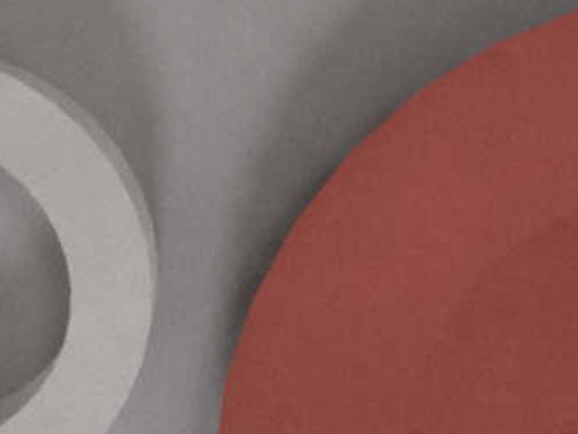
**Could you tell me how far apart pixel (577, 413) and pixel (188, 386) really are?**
Approximately 0.107 meters.

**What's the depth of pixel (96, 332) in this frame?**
Approximately 0.226 meters.

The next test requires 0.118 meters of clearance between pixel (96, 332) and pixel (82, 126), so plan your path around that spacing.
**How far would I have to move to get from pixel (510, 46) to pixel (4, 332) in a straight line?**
Approximately 0.147 meters.

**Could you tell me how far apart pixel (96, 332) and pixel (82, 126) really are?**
Approximately 0.048 meters.

